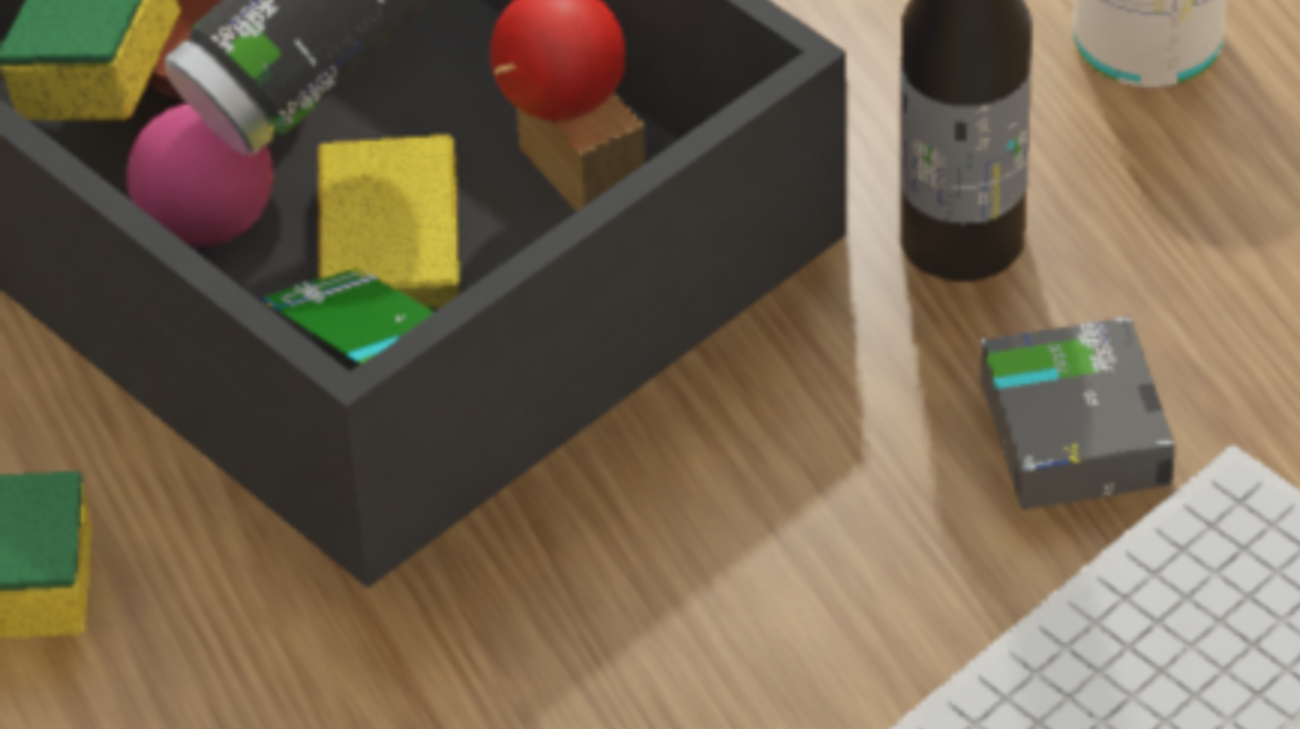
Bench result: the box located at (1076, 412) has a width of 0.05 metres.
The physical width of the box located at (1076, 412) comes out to 0.05 metres.
